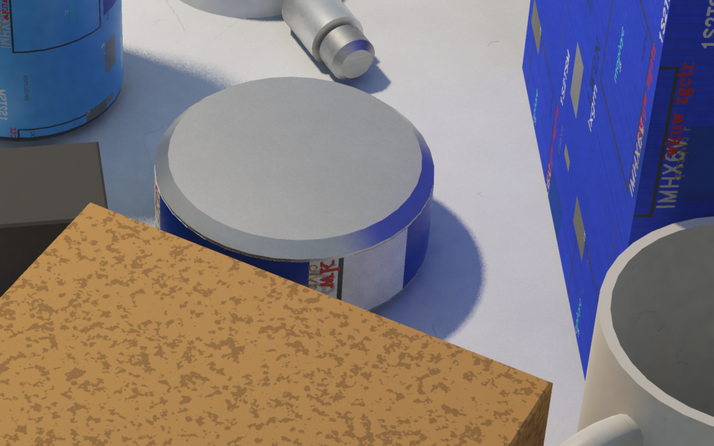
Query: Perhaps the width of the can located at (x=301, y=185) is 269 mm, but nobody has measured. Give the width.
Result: about 85 mm
